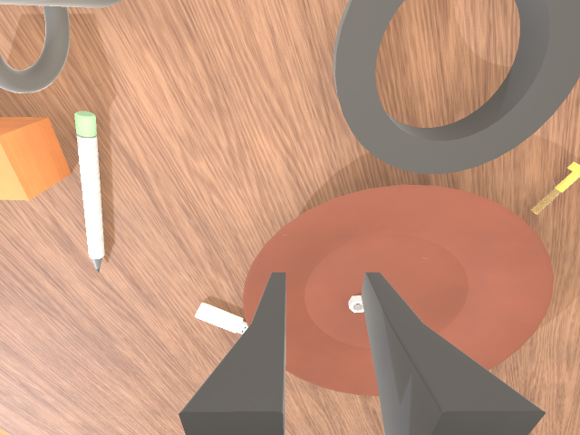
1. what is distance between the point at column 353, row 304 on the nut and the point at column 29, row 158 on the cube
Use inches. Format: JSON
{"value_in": 9.5}
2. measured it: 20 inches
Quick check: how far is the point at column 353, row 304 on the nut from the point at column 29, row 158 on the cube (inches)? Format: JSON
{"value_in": 20}
